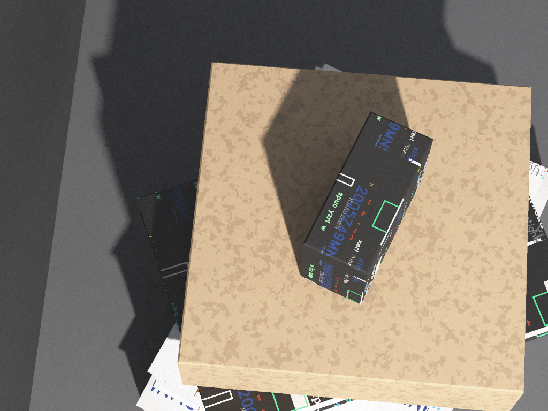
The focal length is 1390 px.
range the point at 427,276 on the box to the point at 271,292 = 69 millimeters
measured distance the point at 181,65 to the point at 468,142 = 219 millimeters
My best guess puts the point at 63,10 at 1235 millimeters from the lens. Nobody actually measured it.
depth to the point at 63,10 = 745 millimeters
